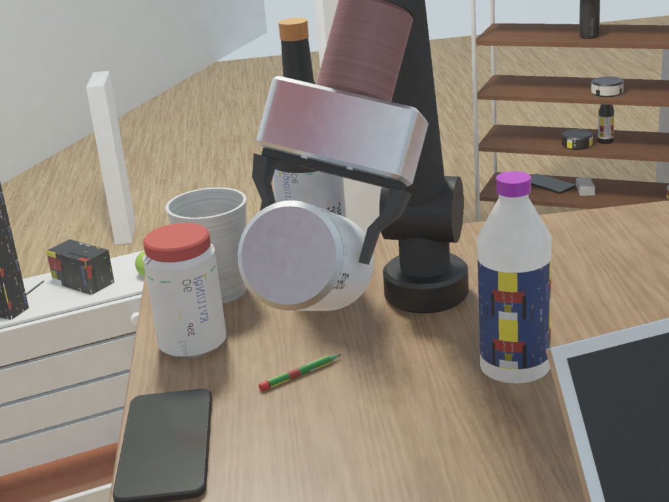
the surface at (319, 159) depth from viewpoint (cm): 73.3
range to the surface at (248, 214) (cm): 354.7
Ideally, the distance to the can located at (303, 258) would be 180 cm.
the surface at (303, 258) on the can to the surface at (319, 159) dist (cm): 7.6
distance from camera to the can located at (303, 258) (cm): 70.1
